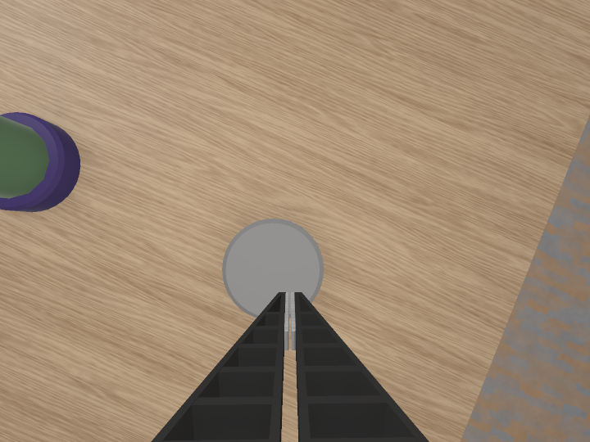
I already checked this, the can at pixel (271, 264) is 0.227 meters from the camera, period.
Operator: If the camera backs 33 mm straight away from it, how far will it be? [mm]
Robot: 260 mm
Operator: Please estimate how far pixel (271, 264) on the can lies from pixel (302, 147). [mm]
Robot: roughly 130 mm
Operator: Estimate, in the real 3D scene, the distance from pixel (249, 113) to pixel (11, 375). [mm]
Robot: roughly 369 mm
